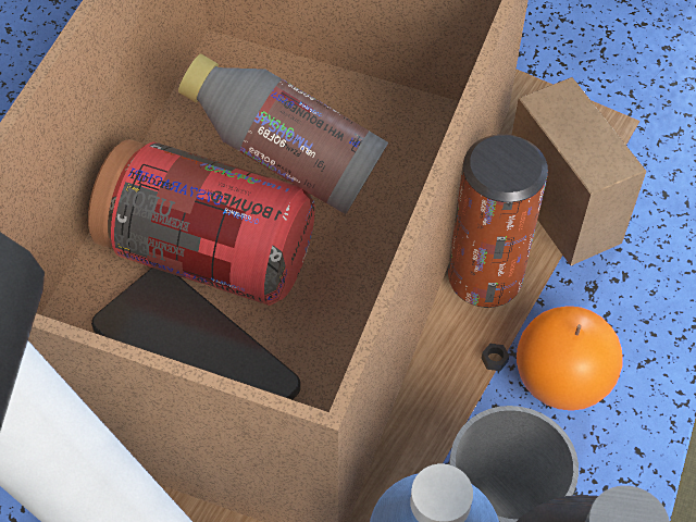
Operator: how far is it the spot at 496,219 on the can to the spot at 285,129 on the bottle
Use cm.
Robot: 14.7 cm.
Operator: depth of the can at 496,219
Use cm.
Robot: 78.5 cm.
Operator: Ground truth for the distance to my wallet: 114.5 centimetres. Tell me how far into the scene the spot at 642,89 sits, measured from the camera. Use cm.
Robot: 99.1 cm.
